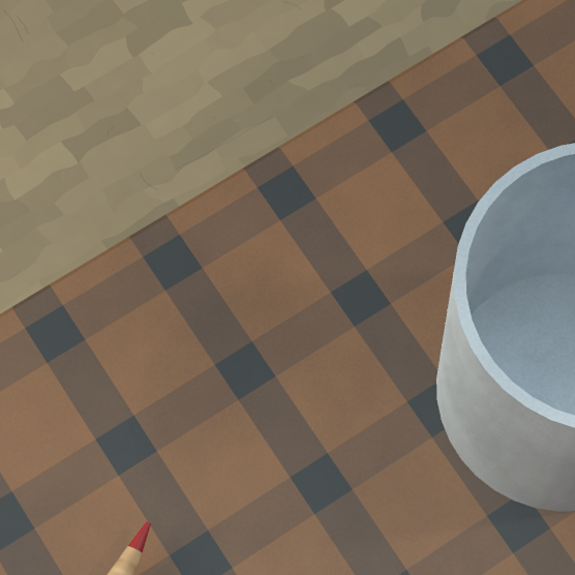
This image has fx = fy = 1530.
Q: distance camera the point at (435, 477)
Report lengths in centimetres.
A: Looks like 46.1 centimeters.
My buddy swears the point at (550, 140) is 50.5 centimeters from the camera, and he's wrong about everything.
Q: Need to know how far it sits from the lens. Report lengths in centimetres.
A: Depth: 49.7 centimeters.
